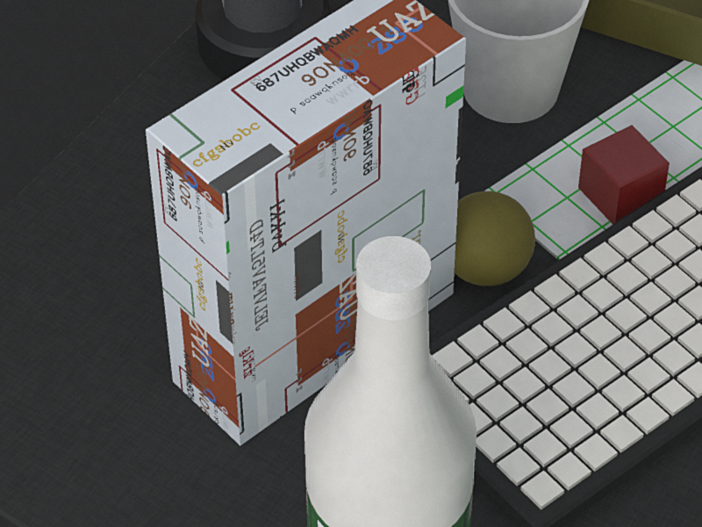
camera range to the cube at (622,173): 1274 millimetres
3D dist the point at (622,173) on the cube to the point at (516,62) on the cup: 92 millimetres
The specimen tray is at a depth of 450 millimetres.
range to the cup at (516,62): 1299 millimetres
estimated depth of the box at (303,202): 1095 millimetres
